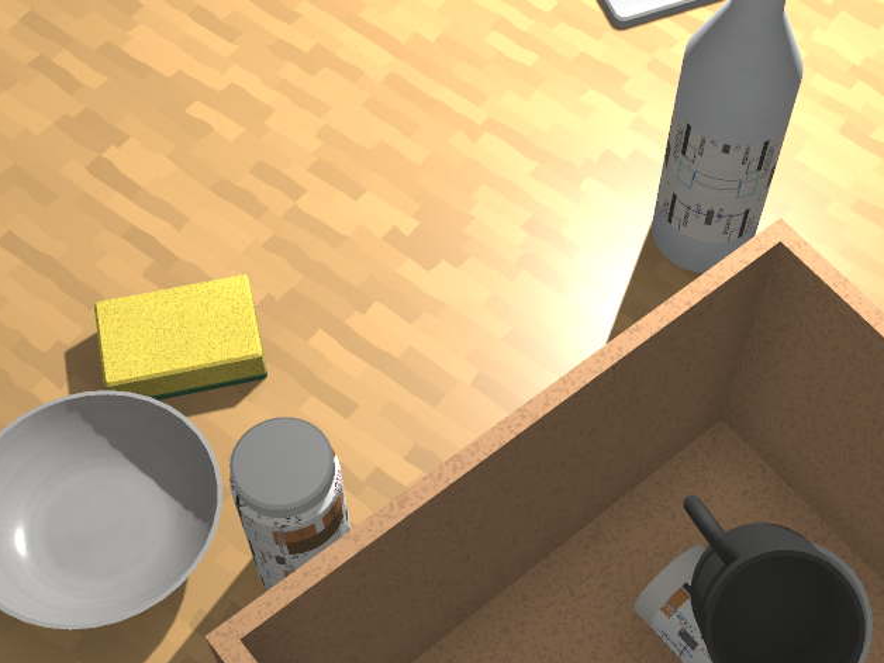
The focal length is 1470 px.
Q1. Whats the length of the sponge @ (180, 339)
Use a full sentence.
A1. Along its longest axis, the sponge @ (180, 339) measures 4 inches.

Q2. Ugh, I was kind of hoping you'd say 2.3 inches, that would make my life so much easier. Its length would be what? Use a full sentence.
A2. Along its longest axis, the sponge @ (180, 339) measures 4 inches.

